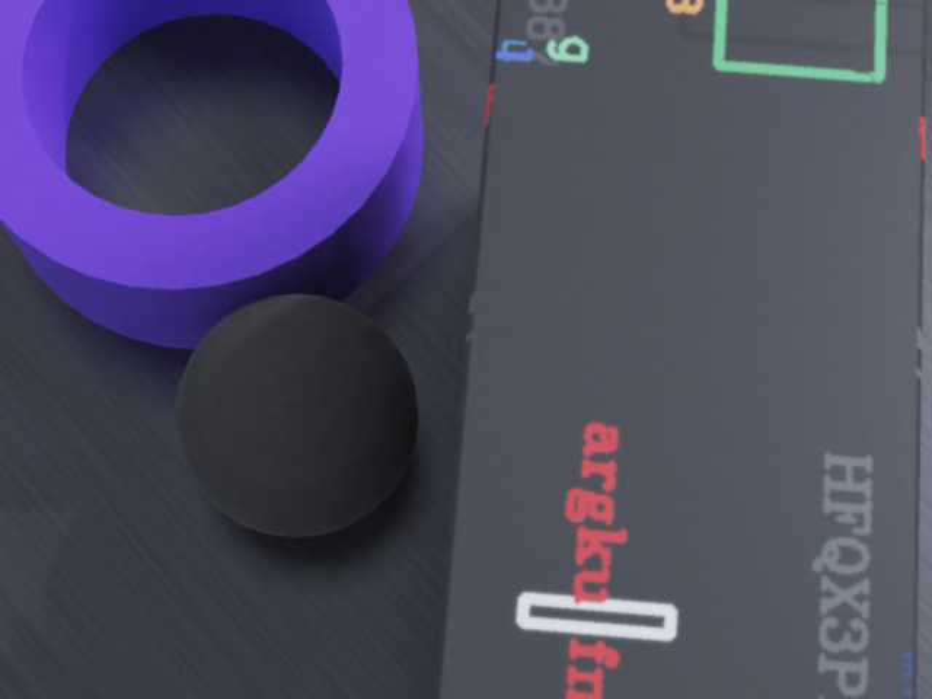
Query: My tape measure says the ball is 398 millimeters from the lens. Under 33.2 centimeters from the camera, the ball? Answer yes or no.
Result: No.
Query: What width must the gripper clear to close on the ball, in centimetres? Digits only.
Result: 5.5
